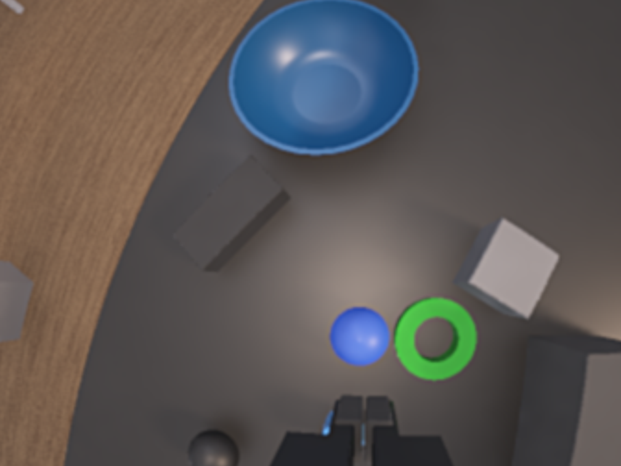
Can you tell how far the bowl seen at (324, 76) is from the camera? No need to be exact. about 30 cm
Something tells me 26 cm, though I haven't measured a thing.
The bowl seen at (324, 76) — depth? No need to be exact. about 30 cm
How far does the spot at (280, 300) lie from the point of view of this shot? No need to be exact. about 28 cm
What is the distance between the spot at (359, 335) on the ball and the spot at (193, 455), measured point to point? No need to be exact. about 15 cm
